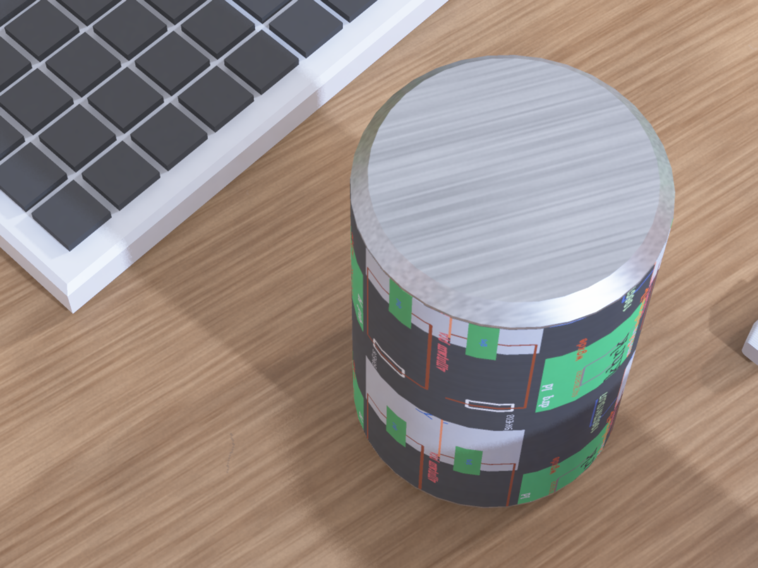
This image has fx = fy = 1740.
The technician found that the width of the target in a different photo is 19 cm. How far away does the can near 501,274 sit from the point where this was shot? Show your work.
Actual size ≈ 7.2 cm
Edge pixels: (351, 281), (654, 281)
Size in pixels = 654 - 351 = 303 px
Depth = focal length × actual size / size in pixels = 1740 × 7.2 / 303 = 41.3 cm
